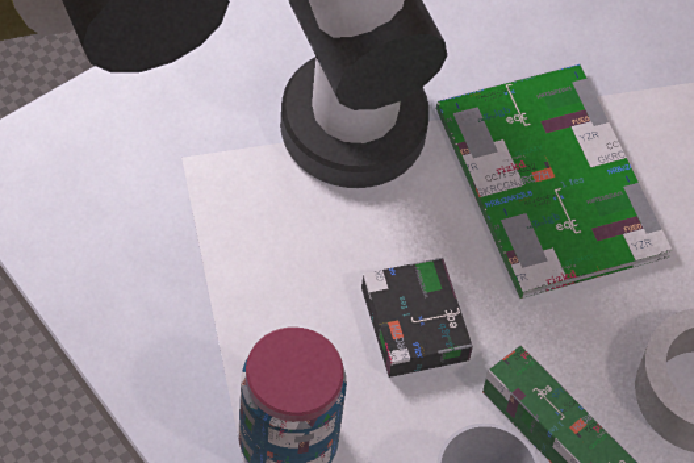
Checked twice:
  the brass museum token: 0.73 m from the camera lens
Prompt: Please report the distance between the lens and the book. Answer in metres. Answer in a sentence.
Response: The depth of the book is 1.88 m.

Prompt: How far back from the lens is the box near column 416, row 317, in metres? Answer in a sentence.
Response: The z-distance from the camera to the box near column 416, row 317 is 1.79 m.

